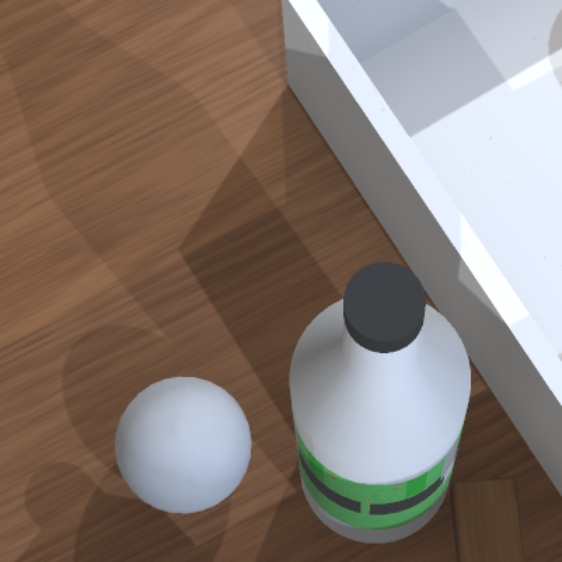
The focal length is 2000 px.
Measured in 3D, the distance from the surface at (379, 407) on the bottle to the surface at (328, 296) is 25.2 cm.
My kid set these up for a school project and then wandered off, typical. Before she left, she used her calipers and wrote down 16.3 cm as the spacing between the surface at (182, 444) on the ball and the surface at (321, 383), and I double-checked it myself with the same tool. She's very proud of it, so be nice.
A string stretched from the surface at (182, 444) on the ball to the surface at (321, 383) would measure 16.3 cm.
